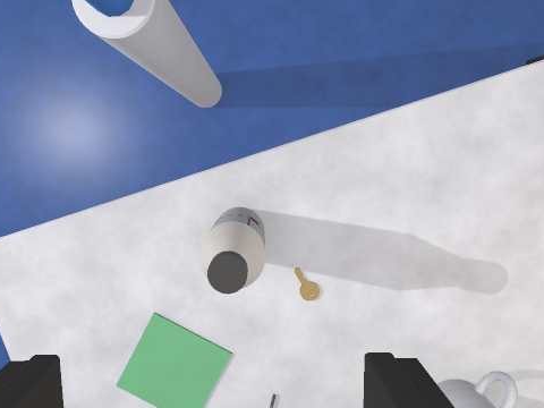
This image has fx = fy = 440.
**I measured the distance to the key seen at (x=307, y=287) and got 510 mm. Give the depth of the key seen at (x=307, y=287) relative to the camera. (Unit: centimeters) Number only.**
51

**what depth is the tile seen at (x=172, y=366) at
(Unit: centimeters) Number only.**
51.9

